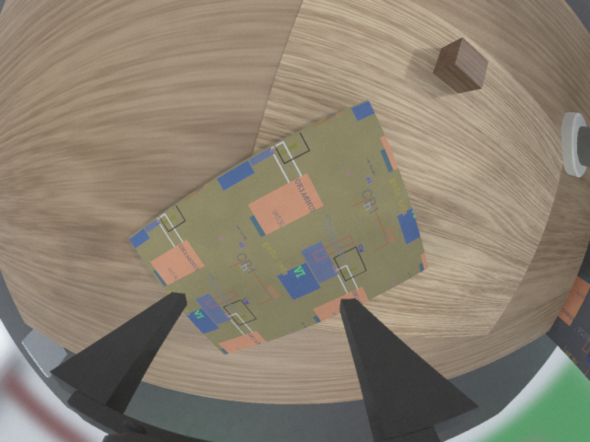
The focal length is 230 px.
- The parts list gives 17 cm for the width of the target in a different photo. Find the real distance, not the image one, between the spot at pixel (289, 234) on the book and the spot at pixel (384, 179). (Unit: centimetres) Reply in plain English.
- Approximately 6.7 cm.
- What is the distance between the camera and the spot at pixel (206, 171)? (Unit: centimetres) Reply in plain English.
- Estimated at 15.3 cm.
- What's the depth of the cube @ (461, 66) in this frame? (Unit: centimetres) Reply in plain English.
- Its depth is about 10.4 cm.
